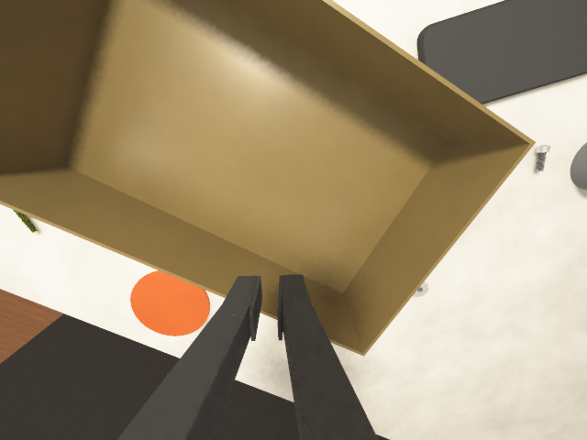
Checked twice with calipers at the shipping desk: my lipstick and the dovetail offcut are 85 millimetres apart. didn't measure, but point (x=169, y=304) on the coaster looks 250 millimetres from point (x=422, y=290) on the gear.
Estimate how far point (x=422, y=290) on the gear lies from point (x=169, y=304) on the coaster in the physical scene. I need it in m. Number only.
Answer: 0.286
